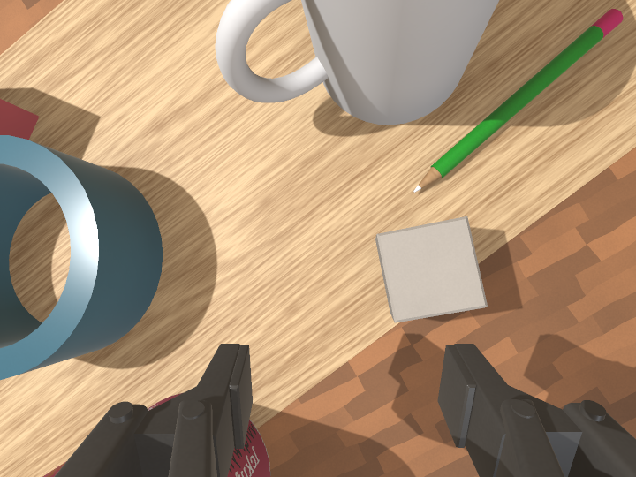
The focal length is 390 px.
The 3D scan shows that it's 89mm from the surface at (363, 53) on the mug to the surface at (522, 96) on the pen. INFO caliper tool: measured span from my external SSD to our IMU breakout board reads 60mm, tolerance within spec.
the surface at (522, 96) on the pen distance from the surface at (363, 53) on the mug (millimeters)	89
